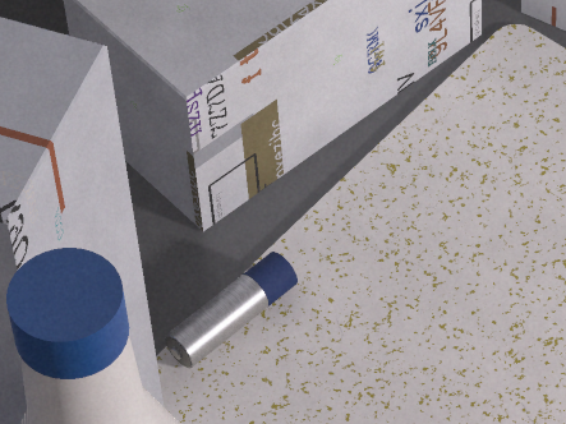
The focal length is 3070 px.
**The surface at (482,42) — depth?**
114.3 centimetres

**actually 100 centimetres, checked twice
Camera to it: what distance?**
100 centimetres

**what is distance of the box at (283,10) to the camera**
92.6 centimetres

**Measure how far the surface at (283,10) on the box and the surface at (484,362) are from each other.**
12.2 centimetres

